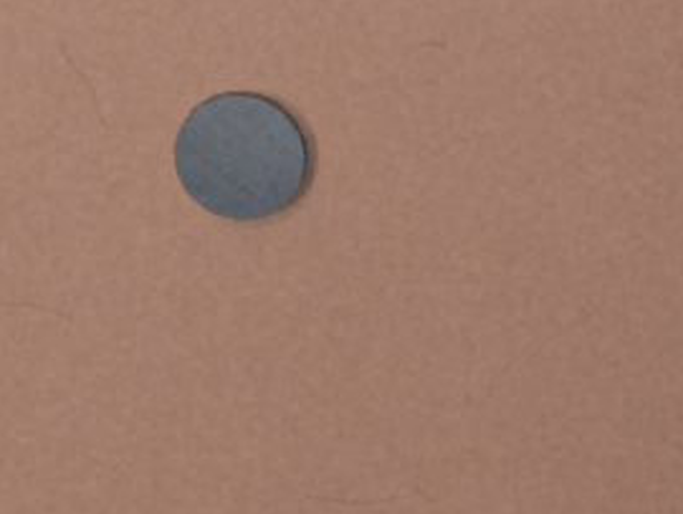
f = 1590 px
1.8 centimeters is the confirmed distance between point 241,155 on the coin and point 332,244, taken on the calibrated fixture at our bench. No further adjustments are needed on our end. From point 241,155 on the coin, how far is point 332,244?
It comes to 1.8 centimeters.
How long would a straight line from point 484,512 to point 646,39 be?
I get 7.4 centimeters.
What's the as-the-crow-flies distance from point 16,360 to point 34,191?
2.6 centimeters
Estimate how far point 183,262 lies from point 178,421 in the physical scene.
I get 2.5 centimeters.
